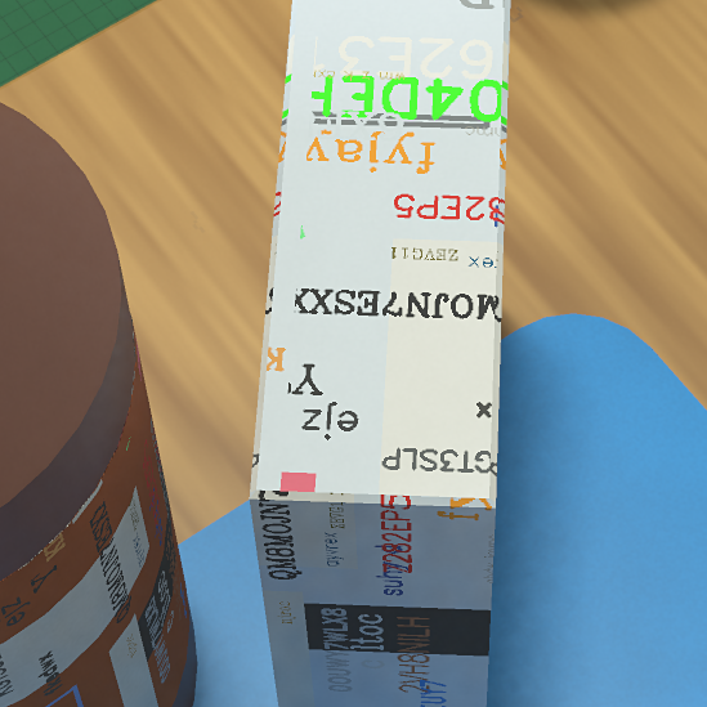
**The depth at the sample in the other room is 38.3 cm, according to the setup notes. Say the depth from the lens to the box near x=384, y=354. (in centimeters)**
30.3

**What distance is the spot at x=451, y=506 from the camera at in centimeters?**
29.4

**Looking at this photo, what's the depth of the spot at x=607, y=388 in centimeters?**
39.4

